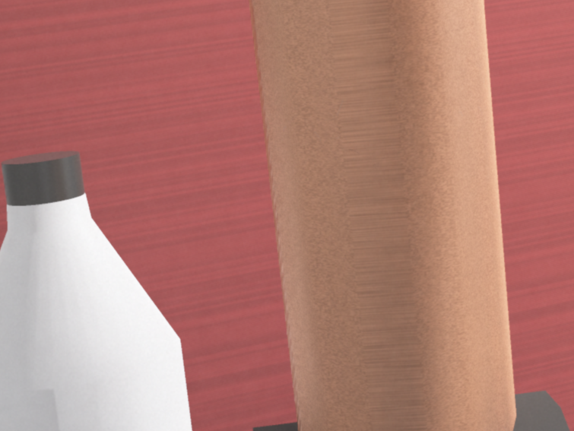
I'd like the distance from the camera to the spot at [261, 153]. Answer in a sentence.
I'd estimate 648 mm.
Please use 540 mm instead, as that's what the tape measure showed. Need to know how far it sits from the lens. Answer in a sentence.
The depth is 540 mm.
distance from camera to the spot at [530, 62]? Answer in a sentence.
It's 577 mm away.
